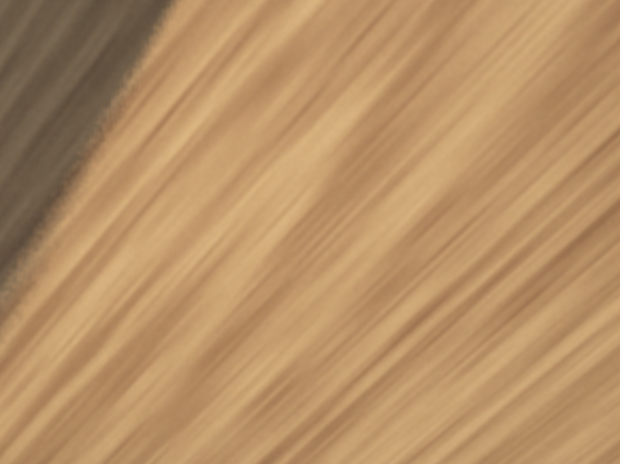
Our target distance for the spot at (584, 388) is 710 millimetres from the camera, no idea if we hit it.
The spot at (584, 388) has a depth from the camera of 176 millimetres.
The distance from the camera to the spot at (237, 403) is 151 millimetres.
